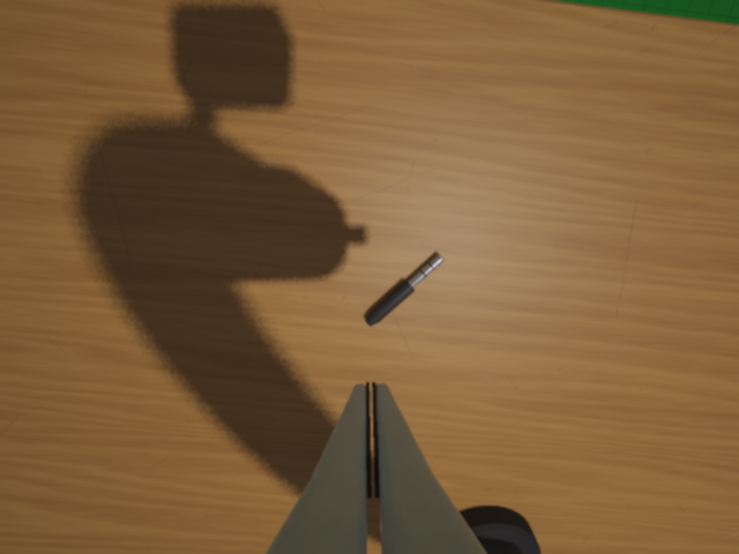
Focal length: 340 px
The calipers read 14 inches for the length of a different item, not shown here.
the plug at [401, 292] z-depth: 9 inches
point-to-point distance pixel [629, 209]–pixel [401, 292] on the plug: 7 inches
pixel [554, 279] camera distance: 10 inches
